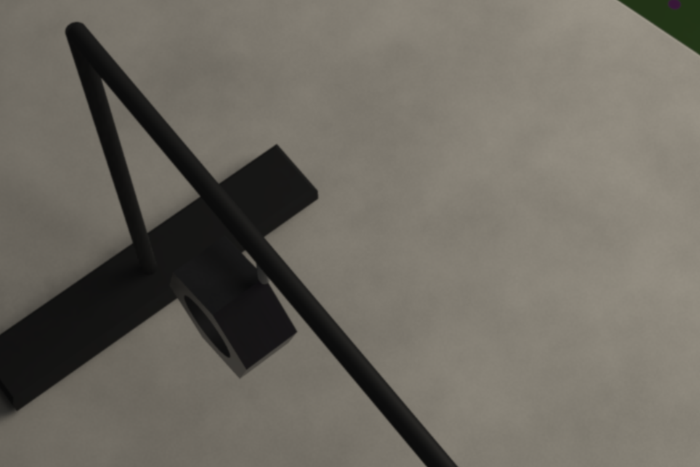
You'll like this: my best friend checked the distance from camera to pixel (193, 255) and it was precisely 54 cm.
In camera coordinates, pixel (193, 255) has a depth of 54 cm.
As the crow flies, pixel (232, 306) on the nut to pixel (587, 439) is 18 cm.
